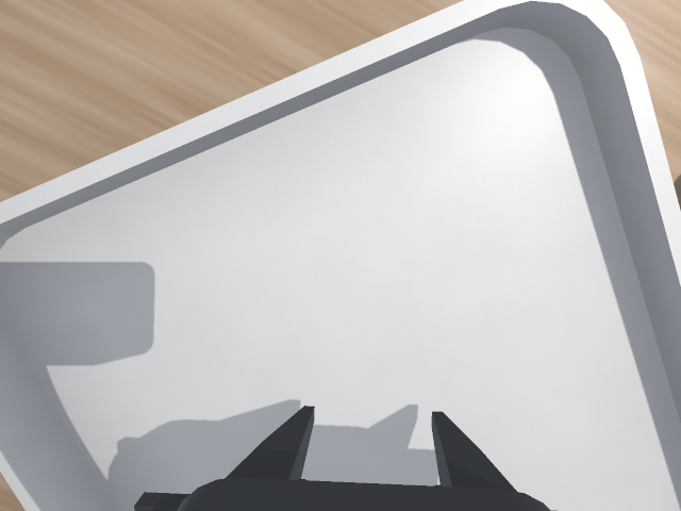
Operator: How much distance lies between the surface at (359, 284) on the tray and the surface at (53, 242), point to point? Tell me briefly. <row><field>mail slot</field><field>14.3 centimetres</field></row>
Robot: It's about 12.3 centimetres.
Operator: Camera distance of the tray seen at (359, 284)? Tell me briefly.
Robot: Close to 18.3 centimetres.
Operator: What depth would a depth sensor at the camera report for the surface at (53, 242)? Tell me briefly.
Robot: 18.9 centimetres from the camera.
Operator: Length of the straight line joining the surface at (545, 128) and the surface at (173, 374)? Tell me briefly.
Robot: roughly 17.9 centimetres
